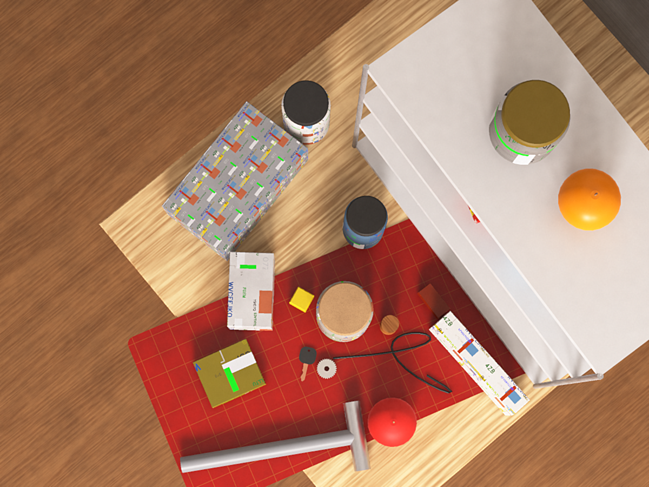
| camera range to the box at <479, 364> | 216 centimetres |
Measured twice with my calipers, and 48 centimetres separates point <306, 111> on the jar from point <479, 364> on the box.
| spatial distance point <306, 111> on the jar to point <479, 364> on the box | 48 centimetres |
